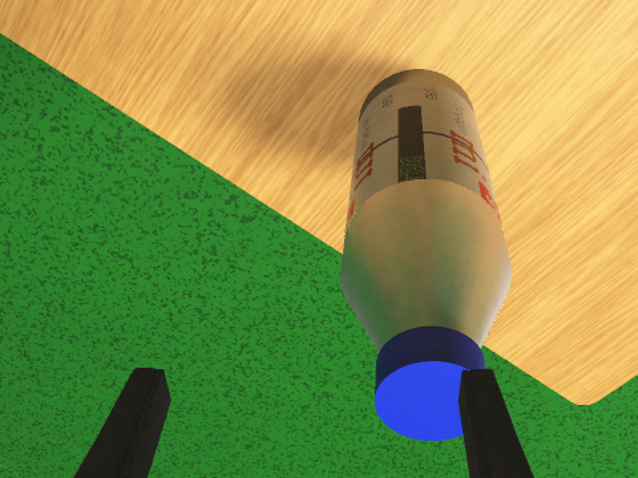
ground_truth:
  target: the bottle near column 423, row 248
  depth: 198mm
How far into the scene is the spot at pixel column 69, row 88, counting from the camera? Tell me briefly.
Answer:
That's 338mm.
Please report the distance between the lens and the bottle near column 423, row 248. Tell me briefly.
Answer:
198mm.
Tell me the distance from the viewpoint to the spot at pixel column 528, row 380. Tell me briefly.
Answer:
421mm.
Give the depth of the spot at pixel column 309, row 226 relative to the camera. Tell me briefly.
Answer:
The depth is 367mm.
